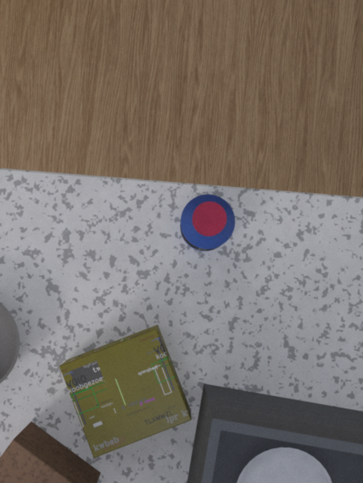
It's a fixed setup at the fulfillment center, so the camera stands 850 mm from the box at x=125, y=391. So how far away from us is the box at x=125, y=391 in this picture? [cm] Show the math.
Distance = 85.0 cm (given)
There's nothing to calculate: the depth is 85.0 cm.
